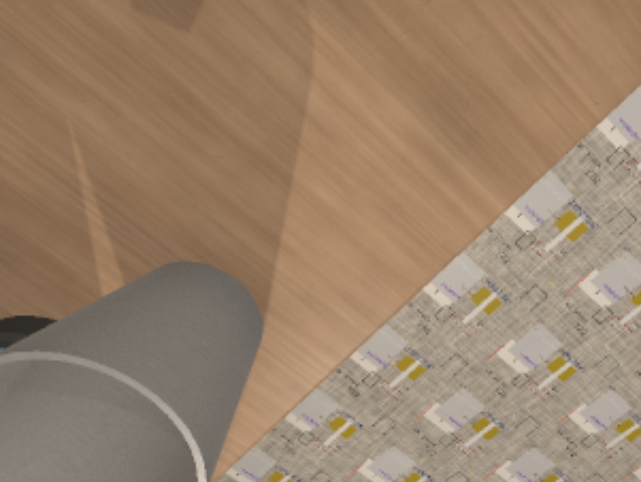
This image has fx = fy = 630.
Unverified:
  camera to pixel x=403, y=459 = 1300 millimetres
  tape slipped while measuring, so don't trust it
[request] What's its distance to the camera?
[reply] Approx. 1195 millimetres
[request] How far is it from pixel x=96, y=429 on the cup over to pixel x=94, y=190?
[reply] Approx. 108 millimetres
